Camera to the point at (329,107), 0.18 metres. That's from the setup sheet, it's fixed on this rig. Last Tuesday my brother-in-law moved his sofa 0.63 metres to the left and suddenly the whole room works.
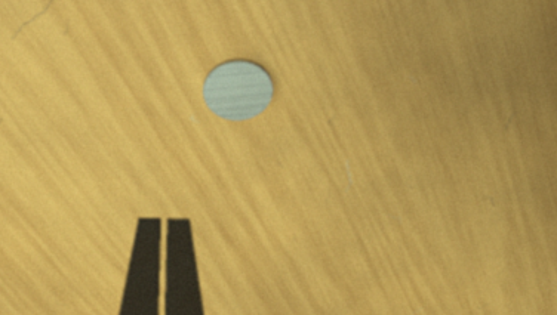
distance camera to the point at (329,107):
0.18 metres
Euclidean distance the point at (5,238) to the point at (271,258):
0.087 metres
